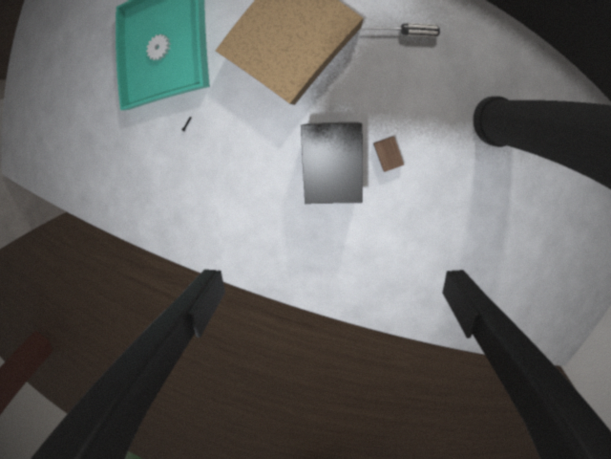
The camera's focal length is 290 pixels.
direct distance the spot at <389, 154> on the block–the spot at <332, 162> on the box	11.7cm
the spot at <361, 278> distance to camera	55.3cm
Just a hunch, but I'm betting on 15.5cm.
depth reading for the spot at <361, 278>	55.3cm
